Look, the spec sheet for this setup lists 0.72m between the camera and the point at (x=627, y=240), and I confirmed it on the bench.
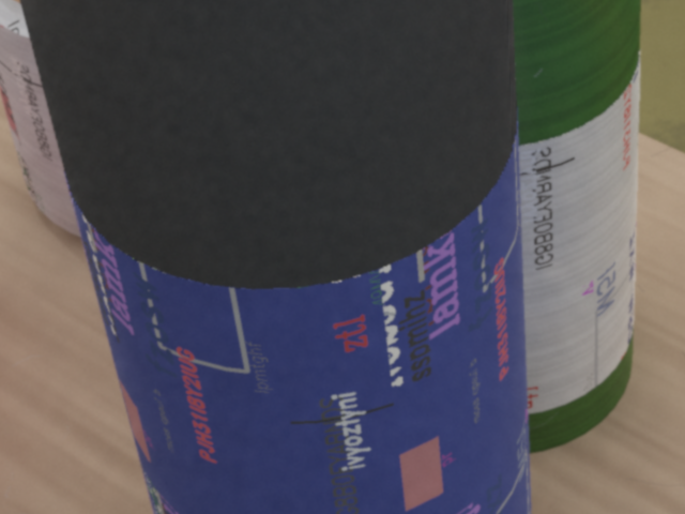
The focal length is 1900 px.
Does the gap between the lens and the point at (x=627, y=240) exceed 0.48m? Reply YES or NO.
YES
